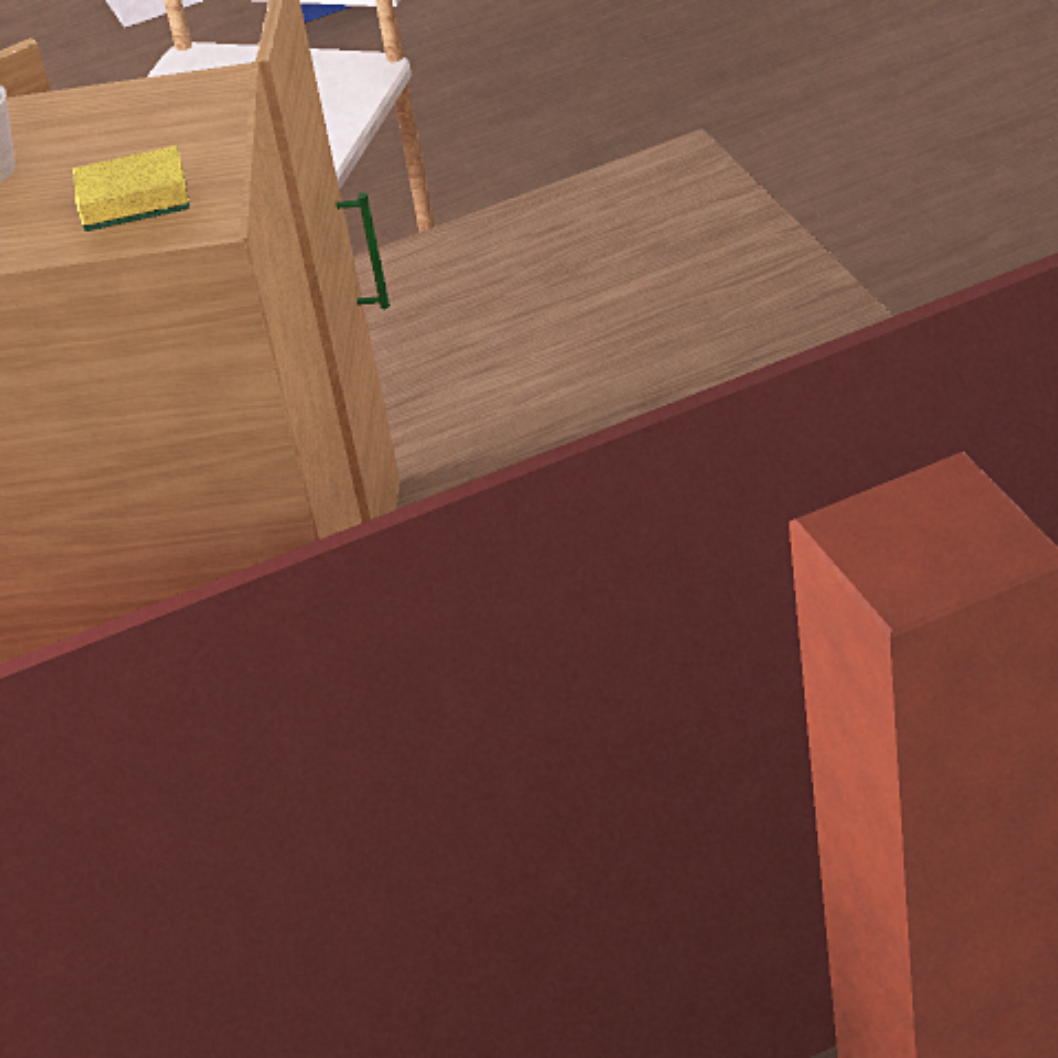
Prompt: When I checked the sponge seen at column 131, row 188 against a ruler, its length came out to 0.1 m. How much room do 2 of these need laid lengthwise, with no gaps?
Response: 0.2 m.

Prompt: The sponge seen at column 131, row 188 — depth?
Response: Approx. 2.54 m.

